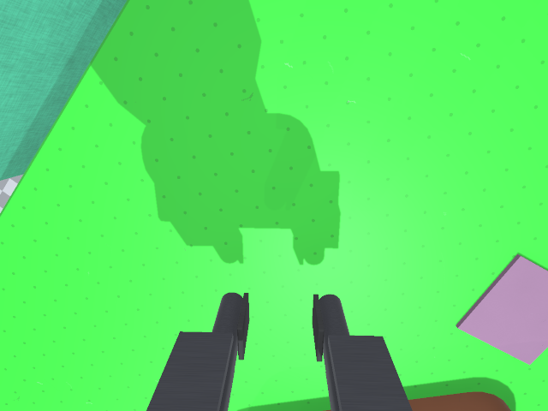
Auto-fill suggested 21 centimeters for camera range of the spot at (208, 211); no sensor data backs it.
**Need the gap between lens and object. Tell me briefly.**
18 centimeters from the camera.

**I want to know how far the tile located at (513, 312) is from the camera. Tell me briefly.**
Maybe 19.1 centimeters.

